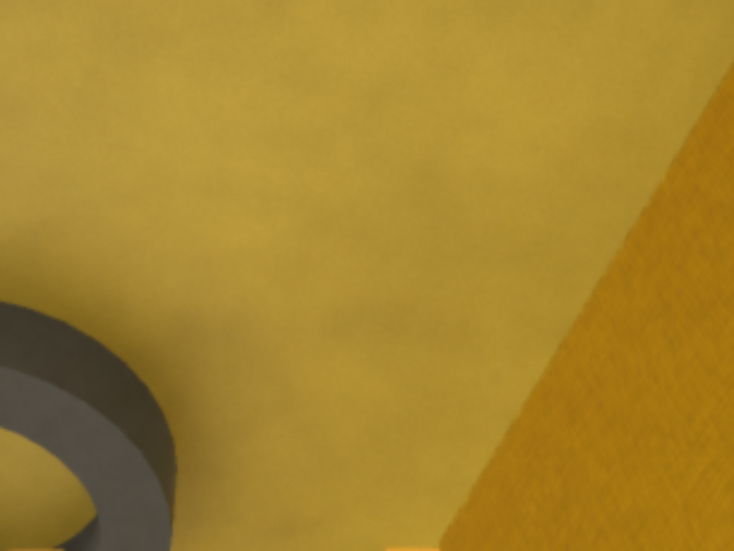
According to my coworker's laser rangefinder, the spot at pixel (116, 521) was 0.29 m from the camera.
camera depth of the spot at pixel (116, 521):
0.29 m
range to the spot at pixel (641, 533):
0.651 m
